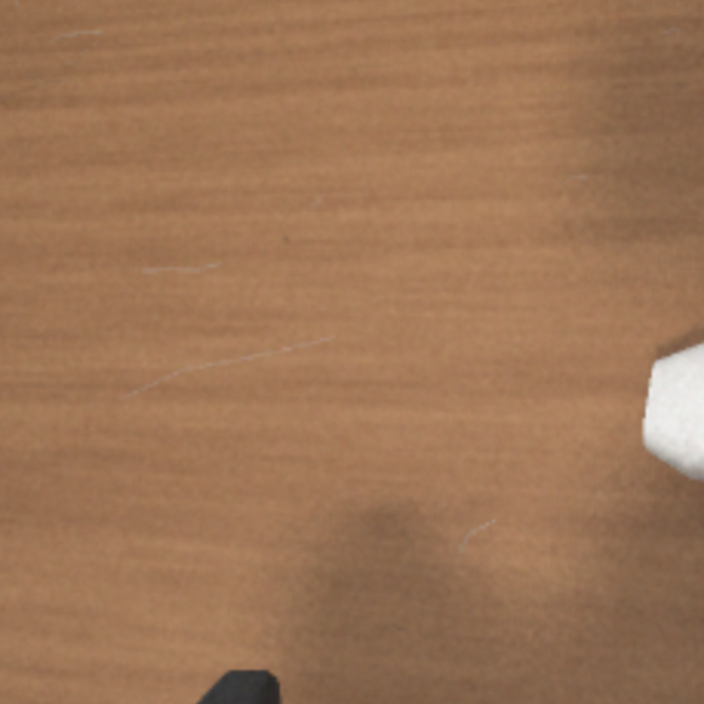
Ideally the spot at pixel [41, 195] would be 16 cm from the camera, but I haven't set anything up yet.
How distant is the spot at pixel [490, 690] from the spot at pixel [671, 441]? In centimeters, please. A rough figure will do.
4
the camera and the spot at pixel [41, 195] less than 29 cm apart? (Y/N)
Y
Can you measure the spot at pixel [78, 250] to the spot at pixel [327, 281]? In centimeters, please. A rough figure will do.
5
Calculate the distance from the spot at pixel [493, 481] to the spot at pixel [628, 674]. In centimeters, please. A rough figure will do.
3
